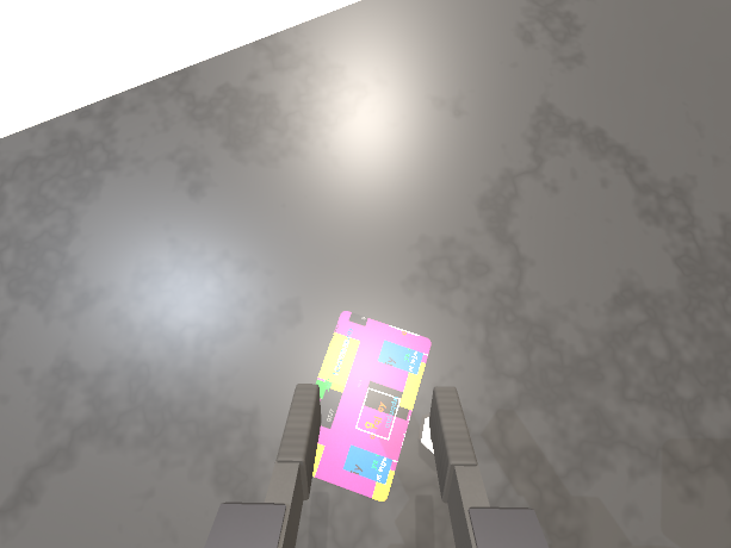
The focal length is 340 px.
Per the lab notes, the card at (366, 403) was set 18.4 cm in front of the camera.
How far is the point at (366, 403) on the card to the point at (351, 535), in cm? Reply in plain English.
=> From the point at (366, 403) on the card to the point at (351, 535) it is 6.2 cm.
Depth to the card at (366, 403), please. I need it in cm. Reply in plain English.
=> The depth of the card at (366, 403) is 18.4 cm.
